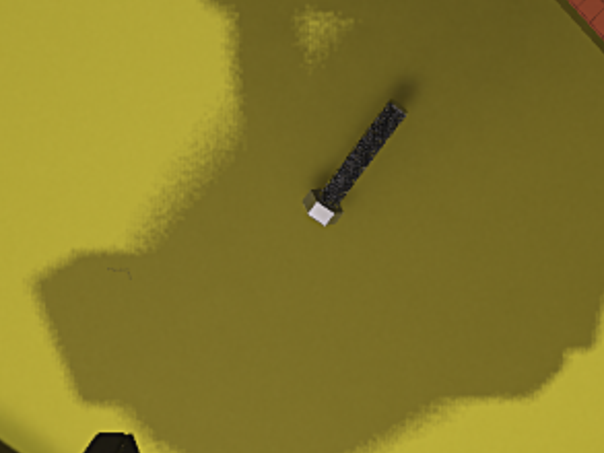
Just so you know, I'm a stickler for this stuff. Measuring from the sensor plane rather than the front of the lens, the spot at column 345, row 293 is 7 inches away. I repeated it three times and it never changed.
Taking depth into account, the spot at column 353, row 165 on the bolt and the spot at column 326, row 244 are 1 inch apart.
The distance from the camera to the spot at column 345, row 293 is 7 inches.
